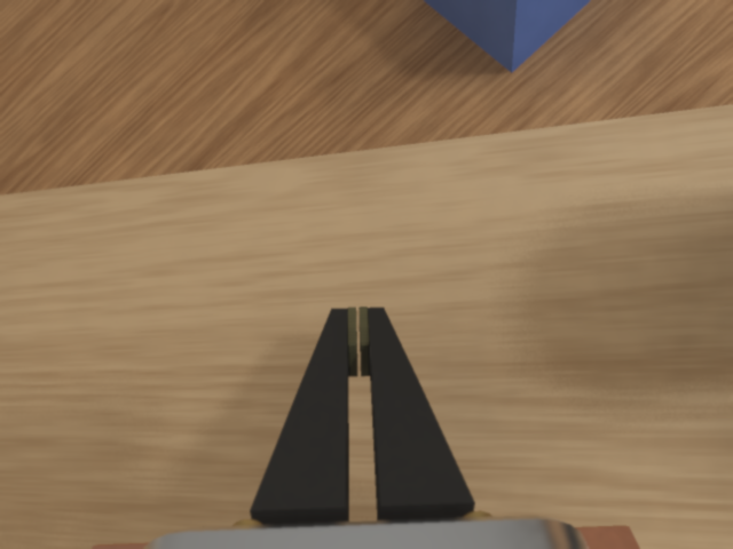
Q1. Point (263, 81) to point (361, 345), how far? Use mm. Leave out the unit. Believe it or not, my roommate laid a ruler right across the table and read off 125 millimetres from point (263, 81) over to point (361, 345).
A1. 125

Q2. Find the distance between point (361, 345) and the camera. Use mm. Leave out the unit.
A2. 113

